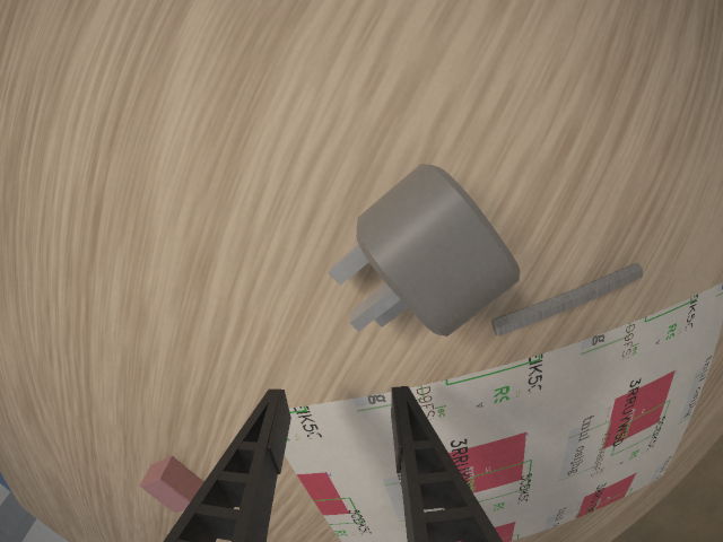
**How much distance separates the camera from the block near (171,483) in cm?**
The block near (171,483) sits 16.2cm from the camera.

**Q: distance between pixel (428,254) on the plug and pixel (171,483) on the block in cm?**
Measured in 3D, the distance from pixel (428,254) on the plug to pixel (171,483) on the block is 20.5cm.

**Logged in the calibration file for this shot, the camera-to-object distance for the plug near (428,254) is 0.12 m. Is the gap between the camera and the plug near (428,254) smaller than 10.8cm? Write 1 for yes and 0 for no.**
0

